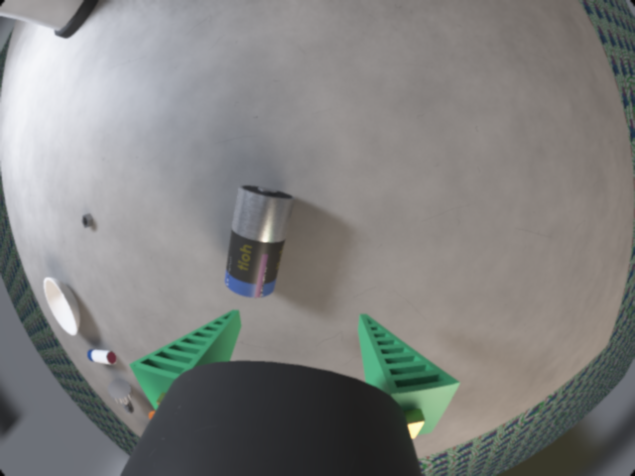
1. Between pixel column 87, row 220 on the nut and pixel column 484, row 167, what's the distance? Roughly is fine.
That's roughly 34 cm.
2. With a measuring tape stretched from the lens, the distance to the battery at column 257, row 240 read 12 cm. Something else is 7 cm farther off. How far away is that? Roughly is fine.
It works out to 19 cm.
